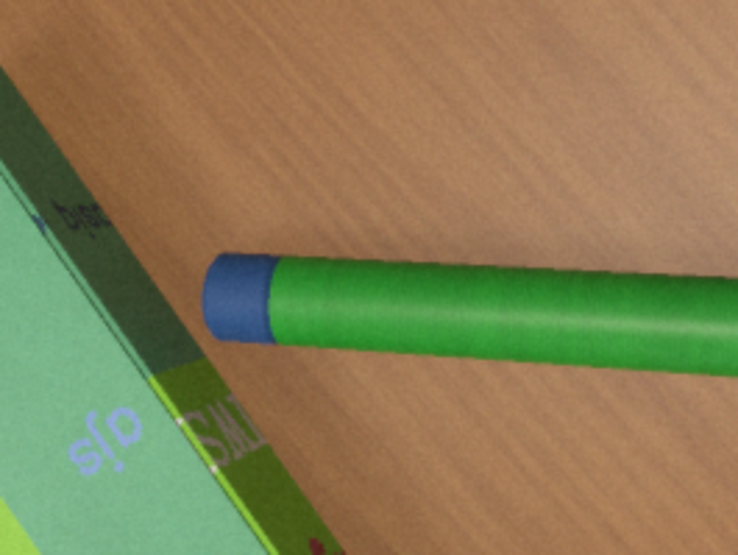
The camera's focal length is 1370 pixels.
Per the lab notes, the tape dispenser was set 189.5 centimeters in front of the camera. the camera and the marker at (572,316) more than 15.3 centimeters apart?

Yep

